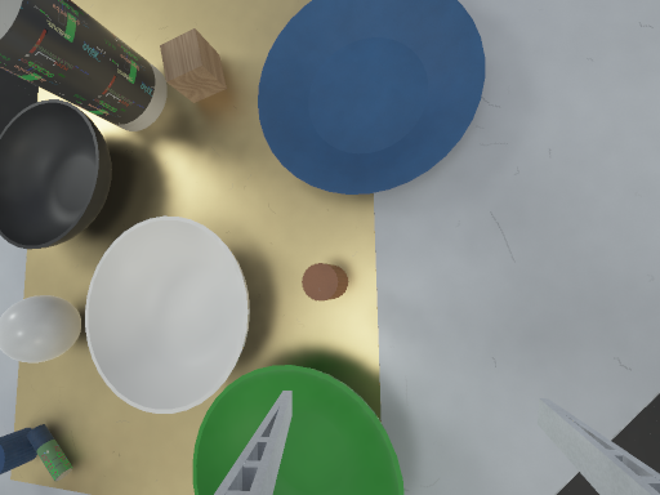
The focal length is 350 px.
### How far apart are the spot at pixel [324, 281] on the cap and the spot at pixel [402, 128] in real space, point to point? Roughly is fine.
13 centimeters

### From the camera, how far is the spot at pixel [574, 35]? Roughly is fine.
23 centimeters

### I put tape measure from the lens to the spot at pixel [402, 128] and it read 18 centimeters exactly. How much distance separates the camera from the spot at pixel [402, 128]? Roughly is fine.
18 centimeters

